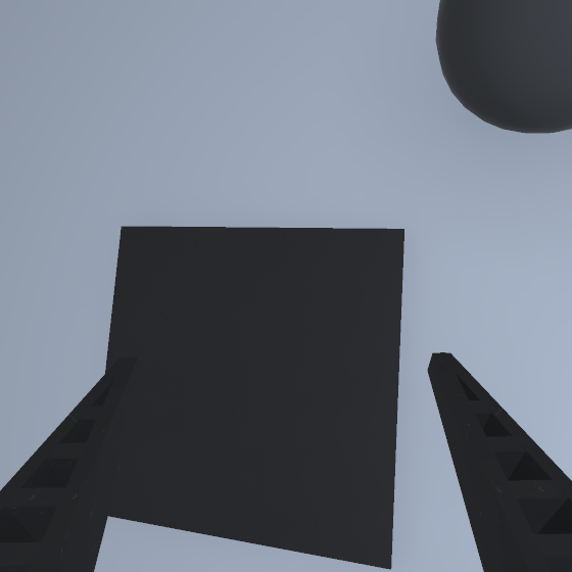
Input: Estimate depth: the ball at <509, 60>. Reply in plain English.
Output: About 9.6 centimetres from the camera.
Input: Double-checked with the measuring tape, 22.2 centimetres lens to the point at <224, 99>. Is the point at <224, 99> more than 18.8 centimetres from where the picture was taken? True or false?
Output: True
